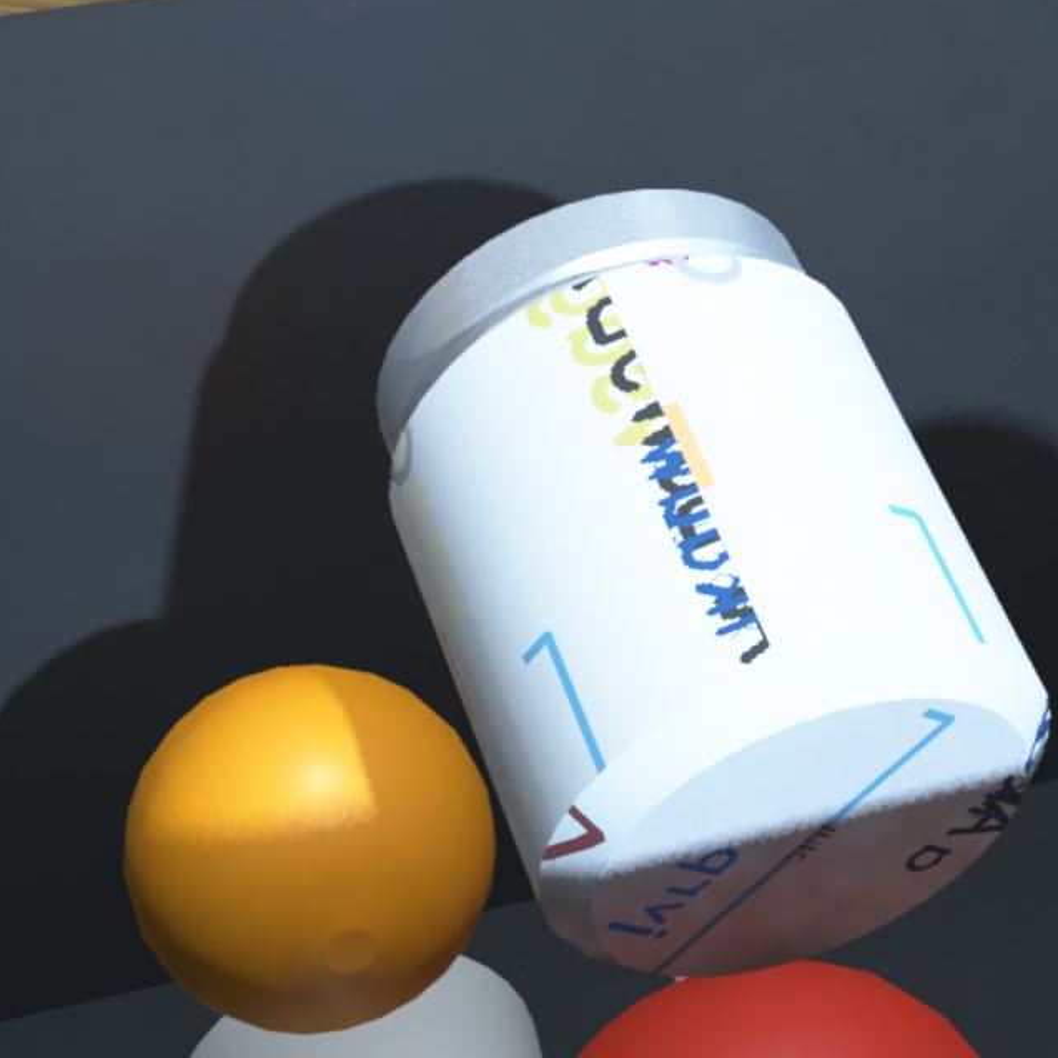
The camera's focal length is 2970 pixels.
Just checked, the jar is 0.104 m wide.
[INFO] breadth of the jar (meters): 0.104
